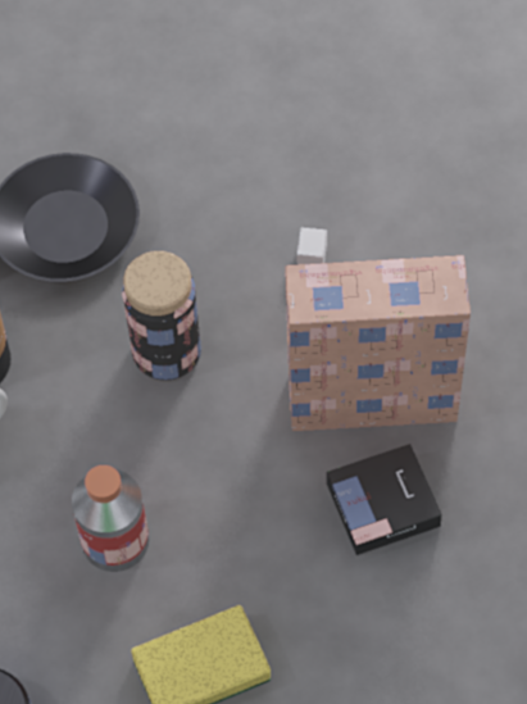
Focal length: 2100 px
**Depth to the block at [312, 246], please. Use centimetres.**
200

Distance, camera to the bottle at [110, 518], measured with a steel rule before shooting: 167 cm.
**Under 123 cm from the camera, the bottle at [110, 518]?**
No

